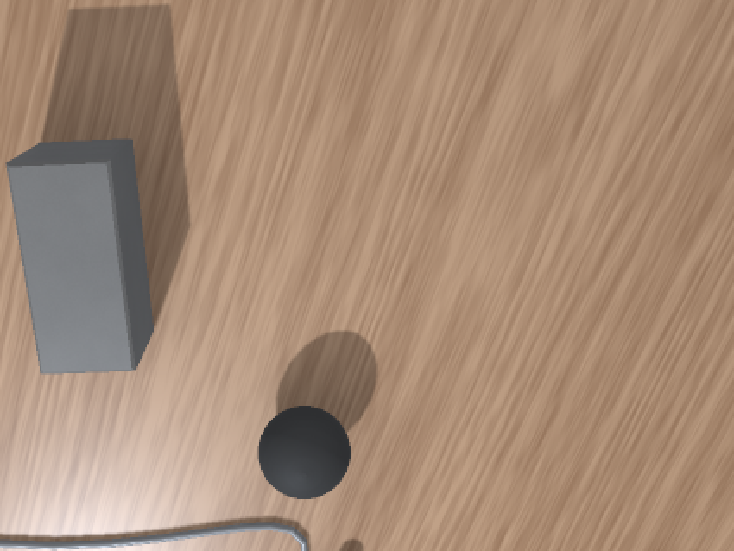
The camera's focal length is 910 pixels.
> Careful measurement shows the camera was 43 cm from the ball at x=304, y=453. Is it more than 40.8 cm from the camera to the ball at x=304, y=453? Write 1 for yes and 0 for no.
1
